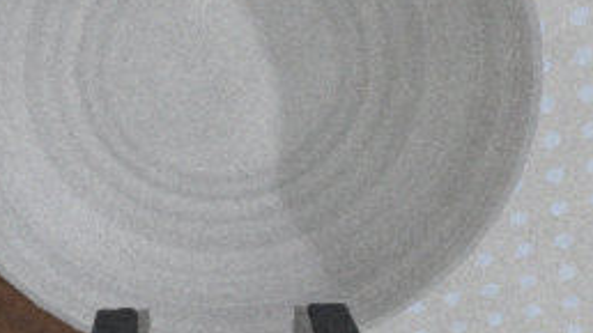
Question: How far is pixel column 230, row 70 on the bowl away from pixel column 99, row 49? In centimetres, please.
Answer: 5 cm.

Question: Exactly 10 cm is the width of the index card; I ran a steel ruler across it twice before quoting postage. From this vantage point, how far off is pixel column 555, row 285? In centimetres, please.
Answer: 33 cm.

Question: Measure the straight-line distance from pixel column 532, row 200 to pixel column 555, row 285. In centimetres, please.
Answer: 4 cm.

